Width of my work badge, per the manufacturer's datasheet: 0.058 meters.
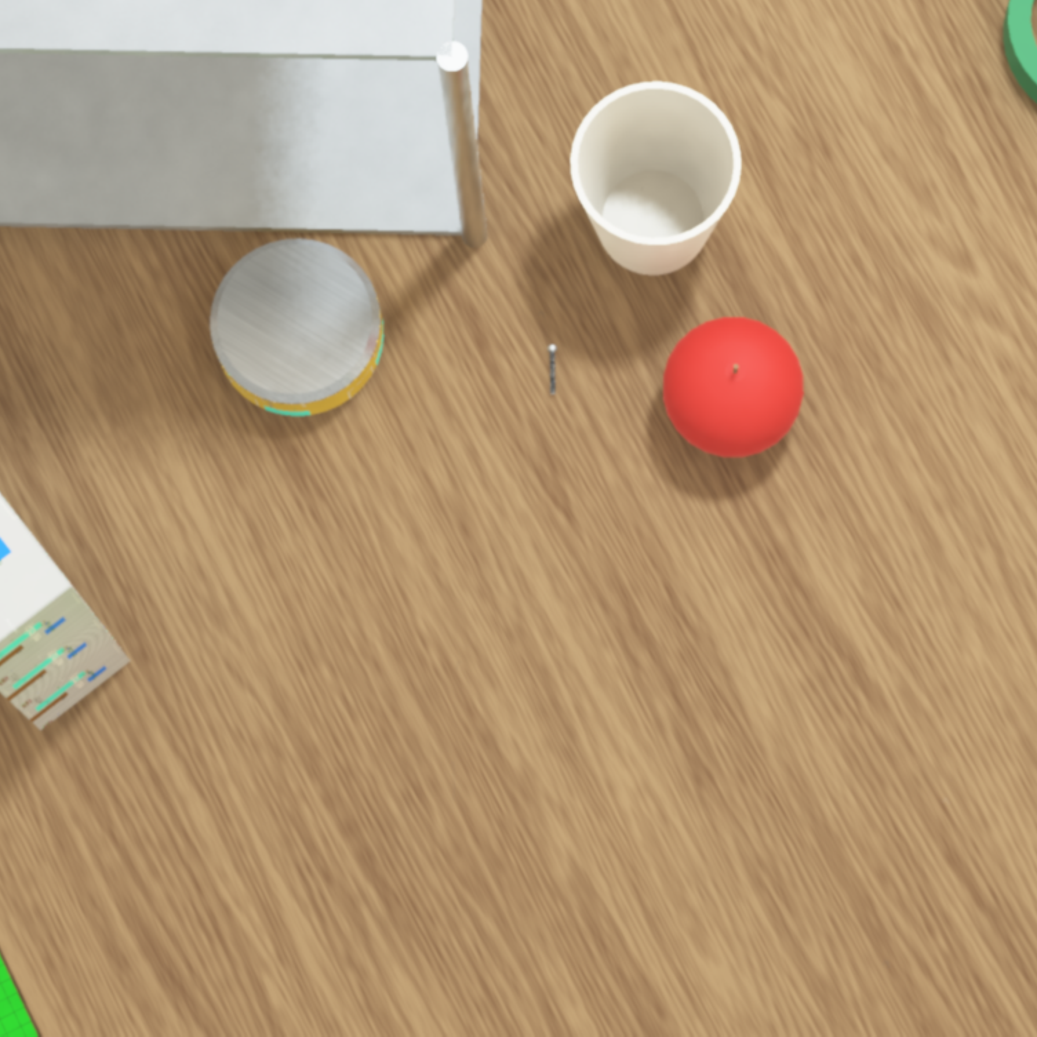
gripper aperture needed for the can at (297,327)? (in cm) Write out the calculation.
Depth ≈ 178.1 cm
Endpoints: (214, 348), (378, 307)
Apparent size = √((378 - 214)² + (348 - 307)²) = 169 px
Focal length ≈ 3580 px
Physical size = depth × apparent size / focal length = 178.1 × 169 / 3580 = 8.4 cm
